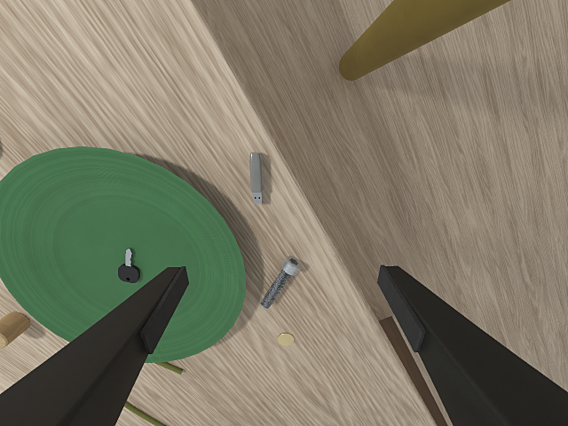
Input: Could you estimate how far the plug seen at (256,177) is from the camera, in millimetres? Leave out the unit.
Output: 215
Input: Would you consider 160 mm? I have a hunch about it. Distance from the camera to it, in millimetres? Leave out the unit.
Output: 215
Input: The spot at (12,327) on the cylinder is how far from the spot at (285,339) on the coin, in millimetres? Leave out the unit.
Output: 315
